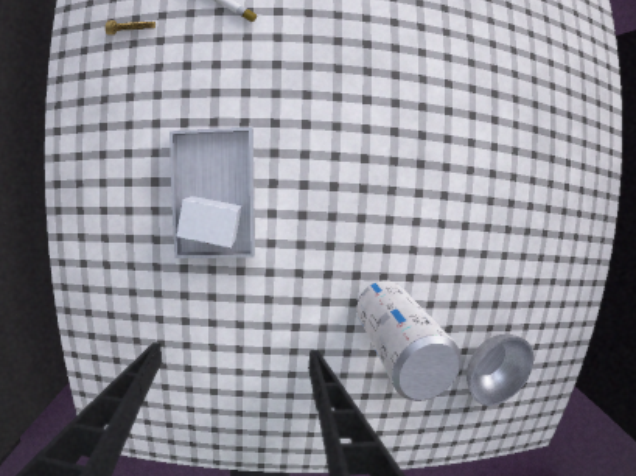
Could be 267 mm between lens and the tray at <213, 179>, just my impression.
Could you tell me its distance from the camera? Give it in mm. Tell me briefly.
About 326 mm.
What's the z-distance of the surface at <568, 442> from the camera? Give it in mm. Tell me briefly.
Close to 1316 mm.
